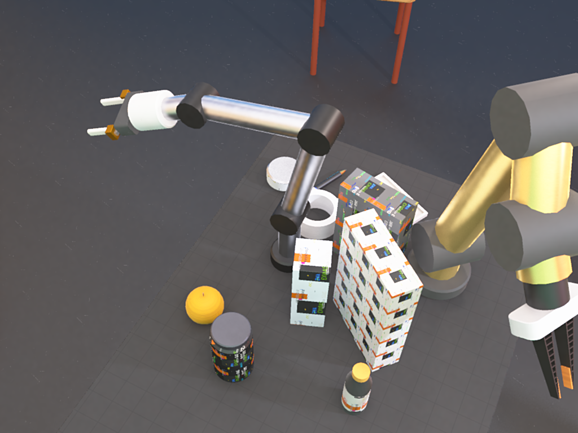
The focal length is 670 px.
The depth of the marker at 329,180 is 157.9 cm.
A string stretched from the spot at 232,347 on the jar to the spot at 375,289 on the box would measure 26.5 cm.
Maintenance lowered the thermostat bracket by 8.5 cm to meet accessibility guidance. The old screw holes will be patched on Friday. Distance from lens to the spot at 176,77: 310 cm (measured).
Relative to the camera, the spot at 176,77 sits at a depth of 310 cm.
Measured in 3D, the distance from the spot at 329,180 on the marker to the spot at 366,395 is 56.4 cm.
